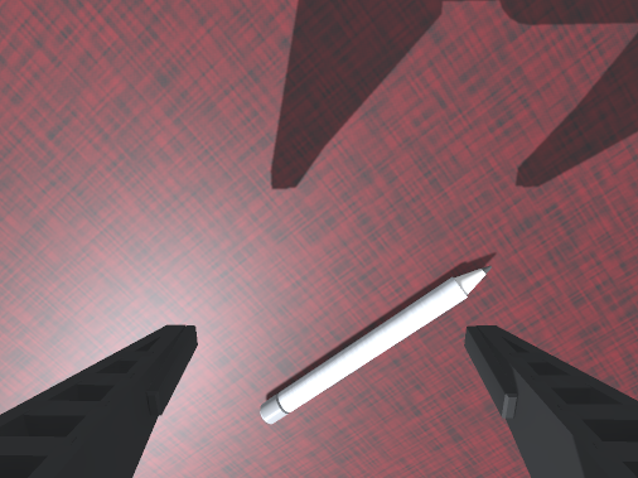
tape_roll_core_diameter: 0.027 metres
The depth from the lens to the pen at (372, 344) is 0.14 metres.
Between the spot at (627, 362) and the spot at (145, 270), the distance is 0.168 metres.
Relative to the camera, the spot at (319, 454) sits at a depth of 0.166 metres.
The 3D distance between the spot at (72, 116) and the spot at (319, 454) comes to 0.145 metres.
